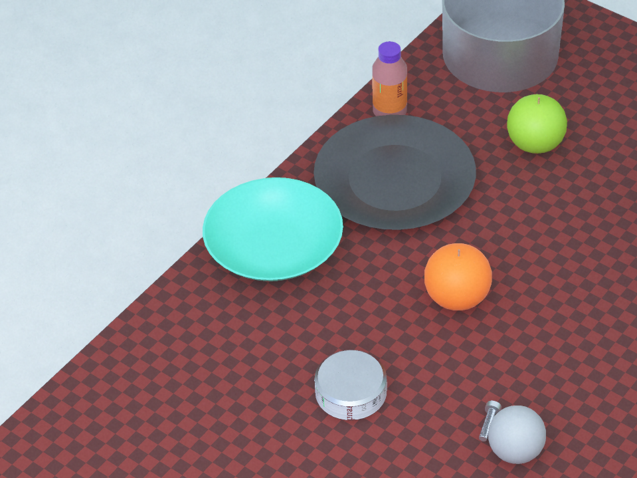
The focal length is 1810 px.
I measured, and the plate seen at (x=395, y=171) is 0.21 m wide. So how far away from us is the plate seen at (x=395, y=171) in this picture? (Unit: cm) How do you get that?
Actual size = 21.0 cm (your figure)
Endpoints: (314, 168), (475, 175)
Size in the image = sqrt((475 - 314)^2 + (175 - 168)^2) = 161 px
Distance = focal length * actual size / size in the image = 1810 * 21.0 / 161 = 236.1 cm
